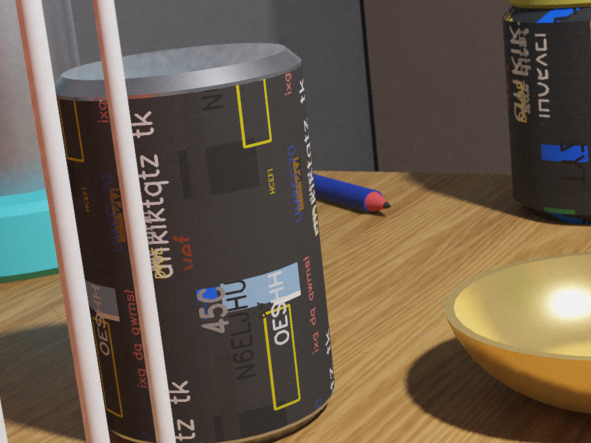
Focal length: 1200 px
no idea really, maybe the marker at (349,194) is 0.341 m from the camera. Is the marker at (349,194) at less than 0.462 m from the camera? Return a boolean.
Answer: False
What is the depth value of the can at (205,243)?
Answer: 0.327 m
